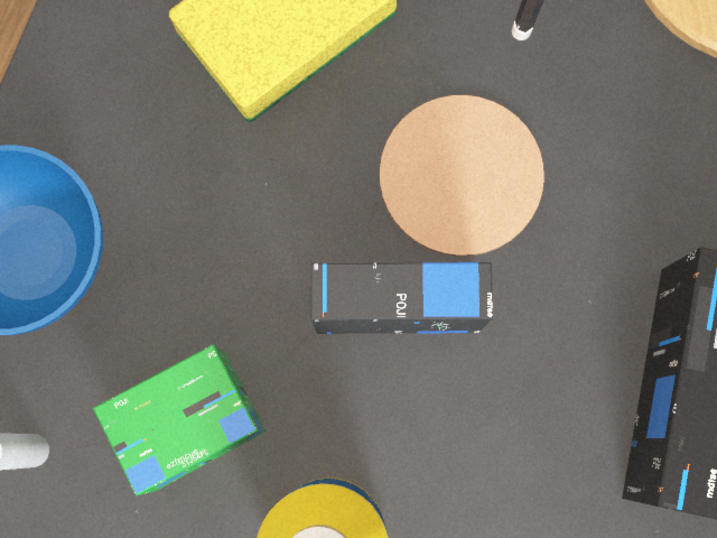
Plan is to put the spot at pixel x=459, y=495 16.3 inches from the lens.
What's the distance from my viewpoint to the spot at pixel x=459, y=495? I'd say 22.5 inches.
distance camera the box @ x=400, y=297 Looks like 20.4 inches.
